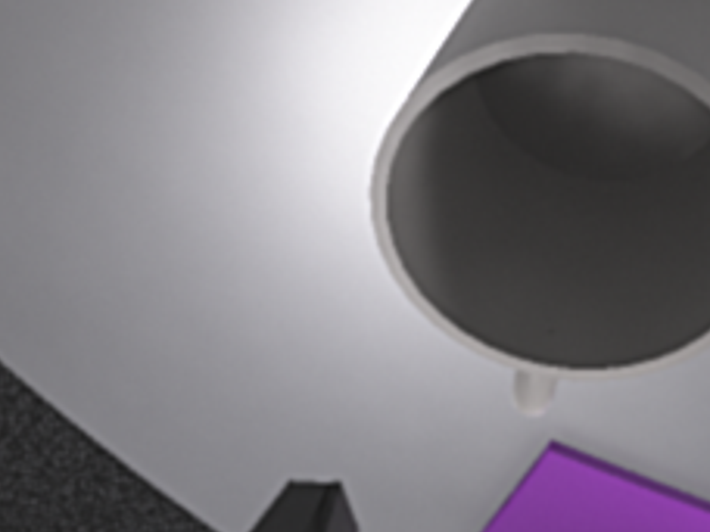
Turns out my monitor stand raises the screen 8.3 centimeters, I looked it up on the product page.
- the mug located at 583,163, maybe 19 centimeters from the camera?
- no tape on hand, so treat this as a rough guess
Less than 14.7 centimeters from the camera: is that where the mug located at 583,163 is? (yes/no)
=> No.
